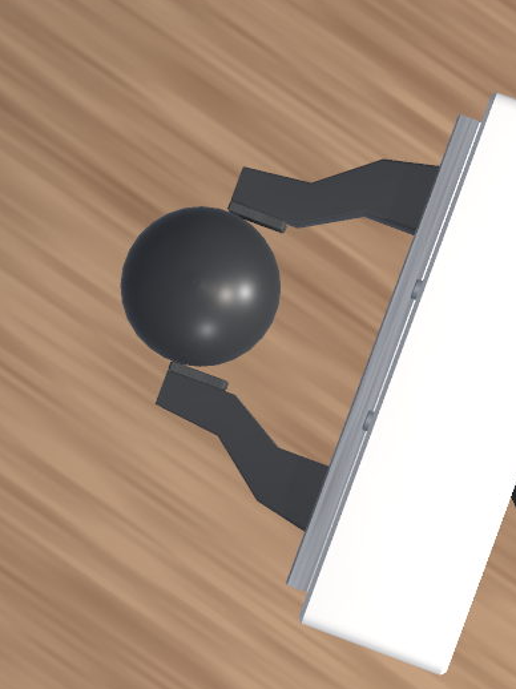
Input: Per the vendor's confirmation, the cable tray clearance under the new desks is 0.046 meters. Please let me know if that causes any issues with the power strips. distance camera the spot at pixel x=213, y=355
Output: 0.899 meters
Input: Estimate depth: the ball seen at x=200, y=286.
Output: 0.888 meters
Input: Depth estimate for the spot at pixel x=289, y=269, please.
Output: 1.2 meters
